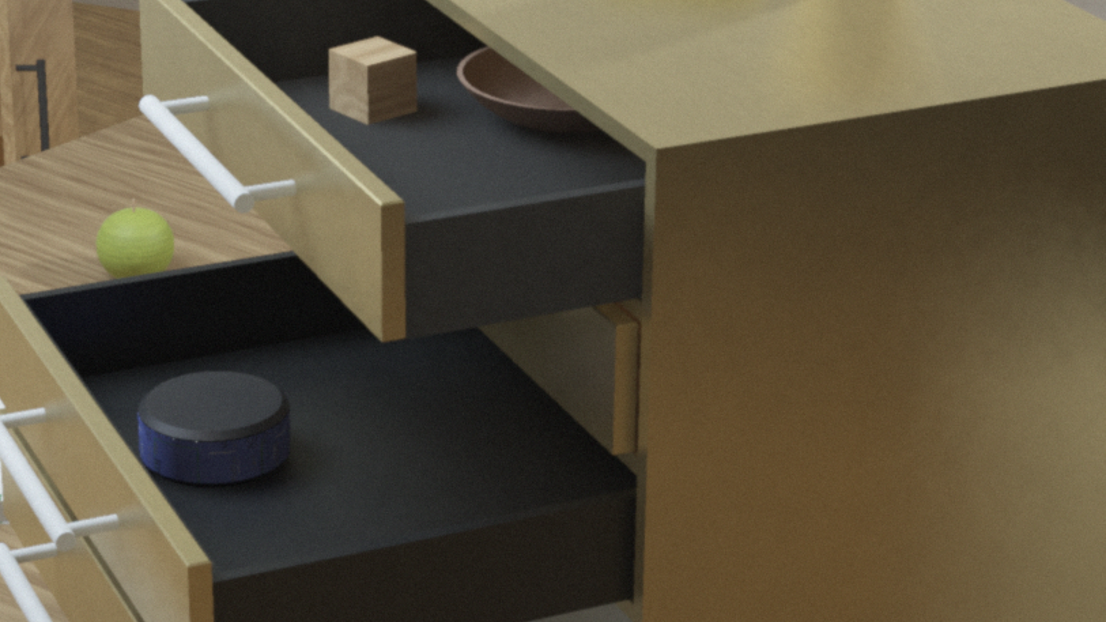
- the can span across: 8 cm.
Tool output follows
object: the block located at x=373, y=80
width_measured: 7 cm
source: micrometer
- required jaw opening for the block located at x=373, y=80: 7 cm.
